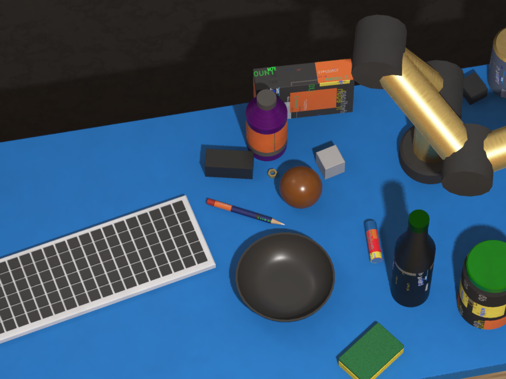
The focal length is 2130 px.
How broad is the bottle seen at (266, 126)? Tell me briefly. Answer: It measures about 0.06 meters.
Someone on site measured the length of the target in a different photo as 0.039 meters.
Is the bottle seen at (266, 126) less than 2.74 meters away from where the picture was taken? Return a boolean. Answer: False
